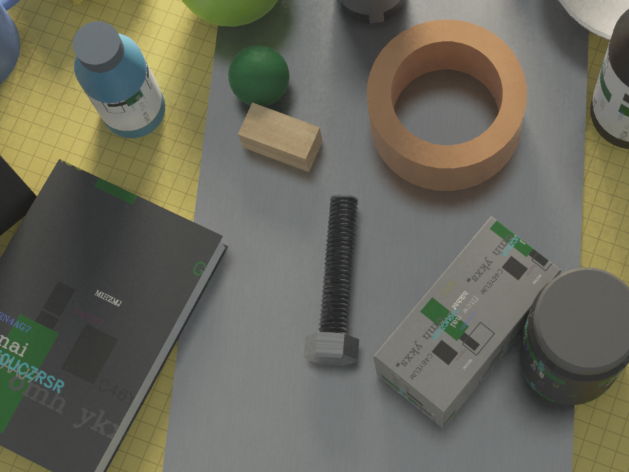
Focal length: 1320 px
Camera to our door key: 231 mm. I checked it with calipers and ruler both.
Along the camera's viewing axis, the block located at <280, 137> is 912 mm out.
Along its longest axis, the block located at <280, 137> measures 55 mm.
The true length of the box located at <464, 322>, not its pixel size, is 127 mm.
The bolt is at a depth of 885 mm.
